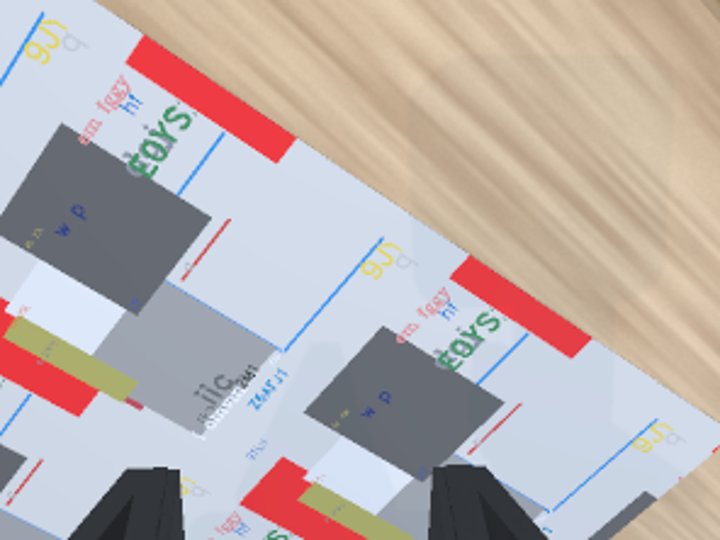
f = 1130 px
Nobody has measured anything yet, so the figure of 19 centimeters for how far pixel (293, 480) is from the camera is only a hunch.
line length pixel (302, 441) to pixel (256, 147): 7 centimeters.
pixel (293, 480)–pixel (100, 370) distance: 5 centimeters.
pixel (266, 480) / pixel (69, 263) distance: 7 centimeters.
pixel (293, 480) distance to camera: 25 centimeters.
